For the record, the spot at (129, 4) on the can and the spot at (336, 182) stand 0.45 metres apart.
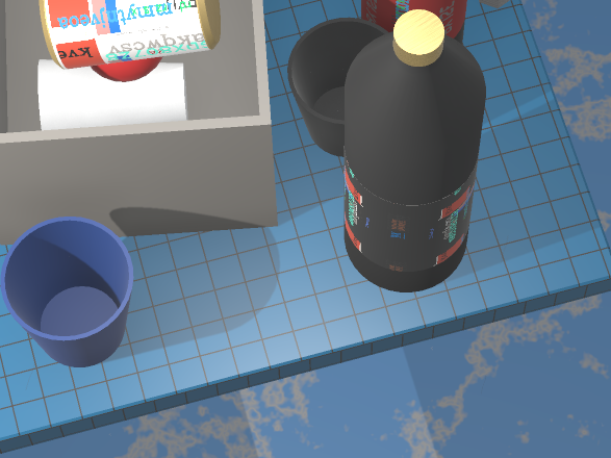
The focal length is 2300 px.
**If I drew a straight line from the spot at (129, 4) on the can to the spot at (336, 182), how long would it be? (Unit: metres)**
0.45 metres

